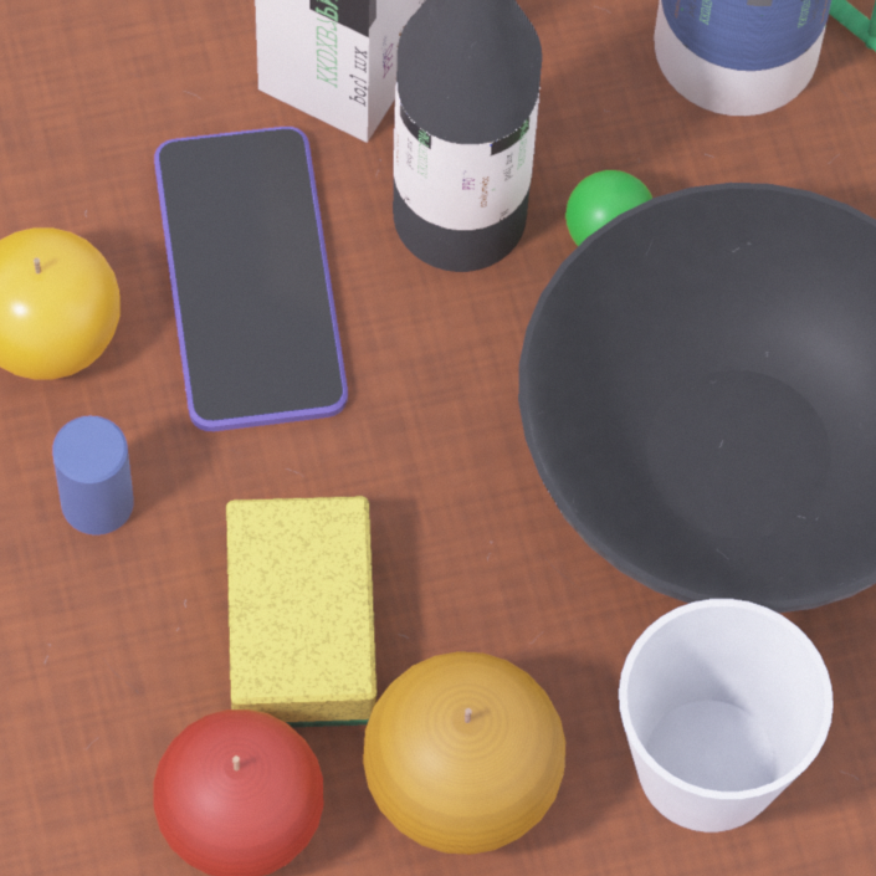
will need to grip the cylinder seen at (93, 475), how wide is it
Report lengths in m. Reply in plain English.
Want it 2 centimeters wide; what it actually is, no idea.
I'd say 0.03 meters.
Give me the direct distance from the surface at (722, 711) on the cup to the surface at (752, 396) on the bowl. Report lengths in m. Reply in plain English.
~0.15 meters
